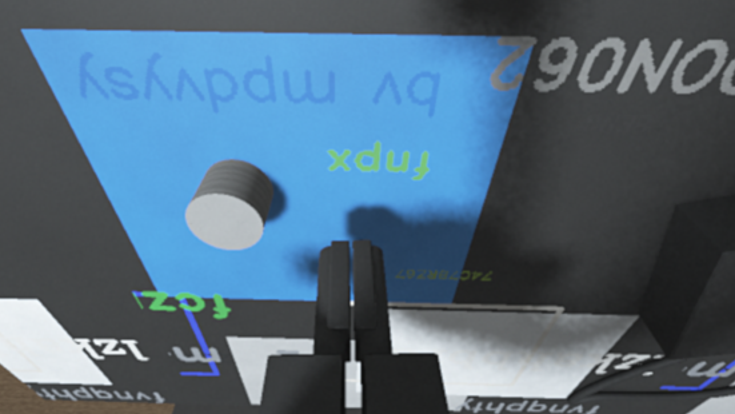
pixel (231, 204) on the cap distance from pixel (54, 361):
0.24 meters
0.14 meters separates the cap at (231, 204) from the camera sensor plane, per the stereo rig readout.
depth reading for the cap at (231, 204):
0.14 meters
